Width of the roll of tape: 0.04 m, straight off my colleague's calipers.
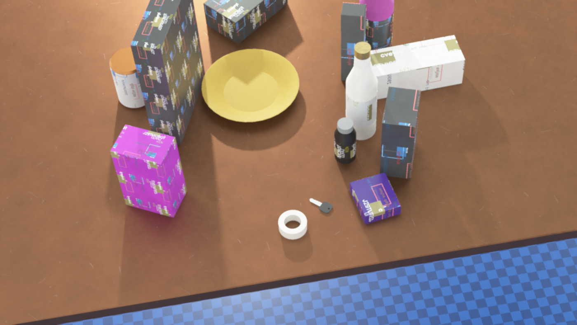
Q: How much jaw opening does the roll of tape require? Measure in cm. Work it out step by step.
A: Real size = 4.0 cm (your figure)
There's nothing to calculate: the width is 4.0 cm.
